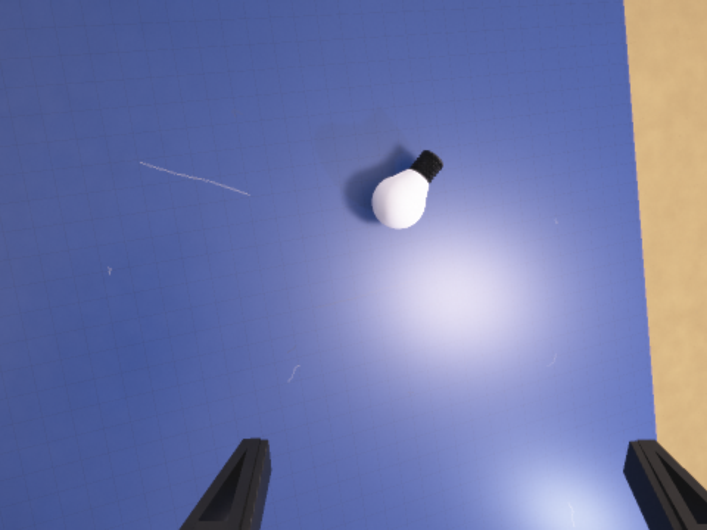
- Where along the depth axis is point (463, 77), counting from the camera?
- 365 mm
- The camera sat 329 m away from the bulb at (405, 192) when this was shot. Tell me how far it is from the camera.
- About 329 mm, going by the photo. Is 329 m a typo?
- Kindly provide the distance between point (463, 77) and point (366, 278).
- 124 mm
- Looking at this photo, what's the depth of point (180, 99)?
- 313 mm
